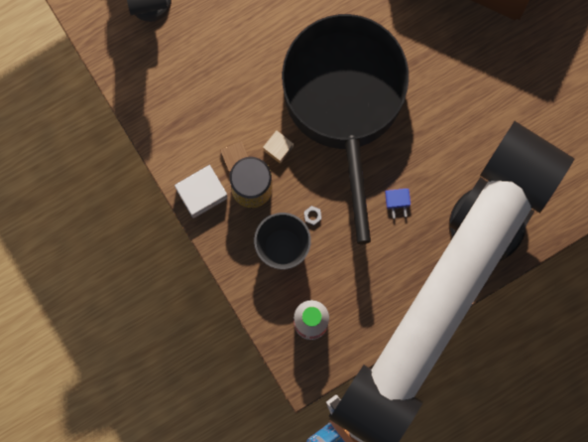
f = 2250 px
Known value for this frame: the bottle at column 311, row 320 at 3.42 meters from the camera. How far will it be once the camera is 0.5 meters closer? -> It works out to 2.92 meters.
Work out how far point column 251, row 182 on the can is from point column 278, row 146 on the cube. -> I get 0.12 meters.
